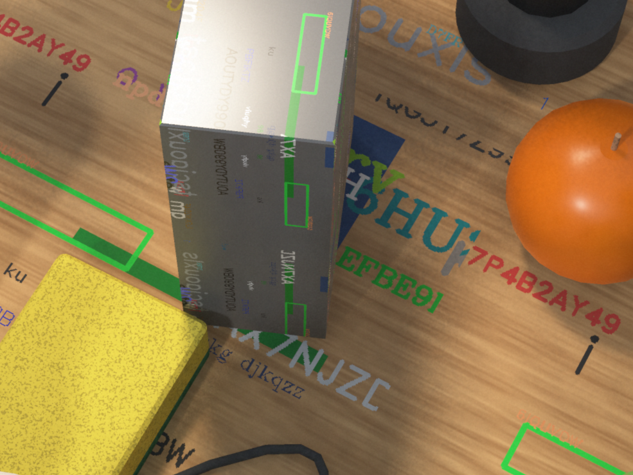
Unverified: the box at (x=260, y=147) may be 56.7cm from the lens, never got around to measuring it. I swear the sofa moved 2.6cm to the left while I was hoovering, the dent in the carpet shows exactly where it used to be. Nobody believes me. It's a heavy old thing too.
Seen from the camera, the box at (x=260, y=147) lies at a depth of 60cm.
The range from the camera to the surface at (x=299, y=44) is 61cm.
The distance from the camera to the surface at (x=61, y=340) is 70.5cm.
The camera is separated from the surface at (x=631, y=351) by 73.9cm.
